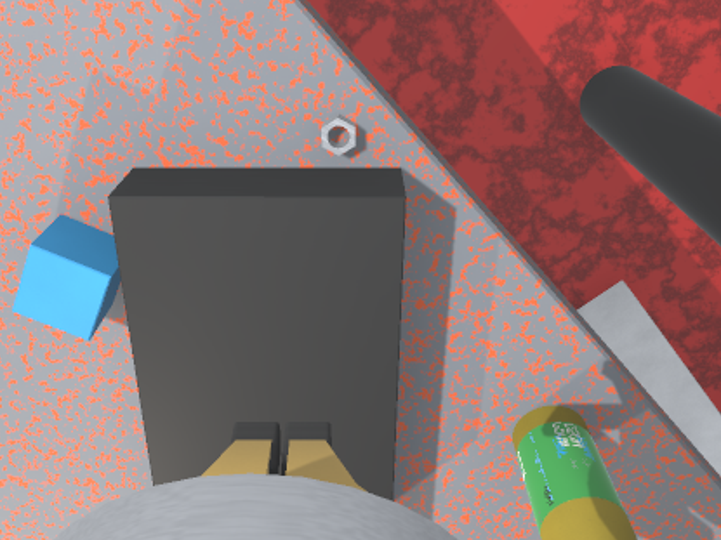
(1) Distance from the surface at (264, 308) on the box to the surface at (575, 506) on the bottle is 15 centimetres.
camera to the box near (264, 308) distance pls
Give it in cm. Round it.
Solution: 29
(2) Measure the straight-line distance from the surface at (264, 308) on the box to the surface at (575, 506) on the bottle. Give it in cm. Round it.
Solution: 15
